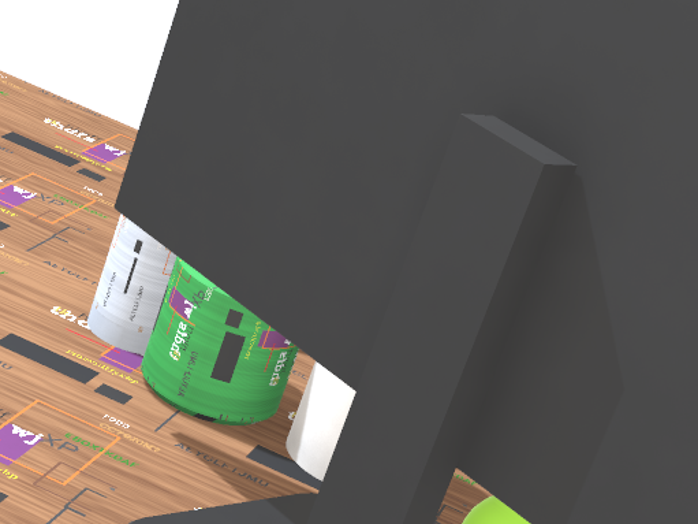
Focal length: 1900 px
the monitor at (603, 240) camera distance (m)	0.87
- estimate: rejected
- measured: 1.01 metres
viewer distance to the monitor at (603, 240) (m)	1.01
